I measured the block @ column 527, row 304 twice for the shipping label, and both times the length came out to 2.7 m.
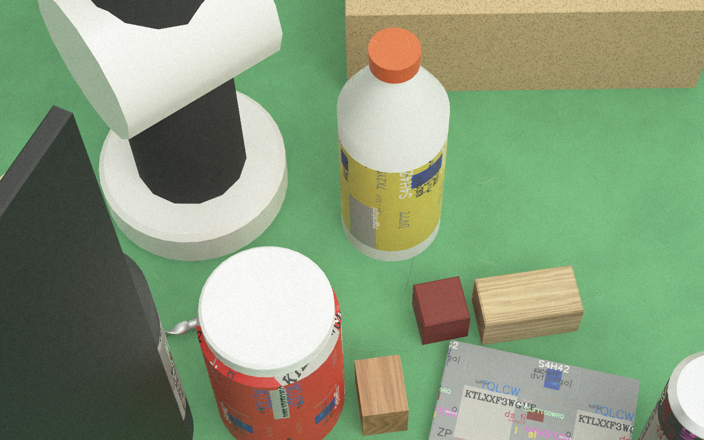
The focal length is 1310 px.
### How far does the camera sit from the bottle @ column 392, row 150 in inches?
30.6 inches

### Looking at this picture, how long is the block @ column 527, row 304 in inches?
Roughly 2.7 inches. The 2.7 m figure must have the wrong number or unit.

